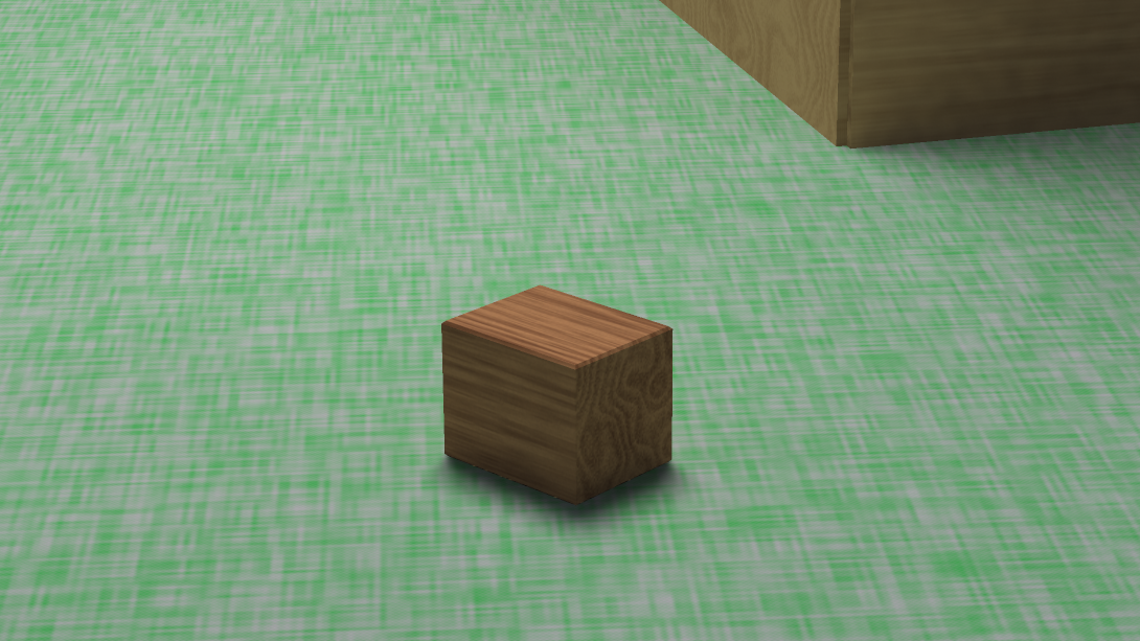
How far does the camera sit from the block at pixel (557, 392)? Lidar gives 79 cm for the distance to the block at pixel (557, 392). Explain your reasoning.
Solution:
Distance from the camera ~ 79.0 cm (your figure)
So the depth is 79.0 cm.
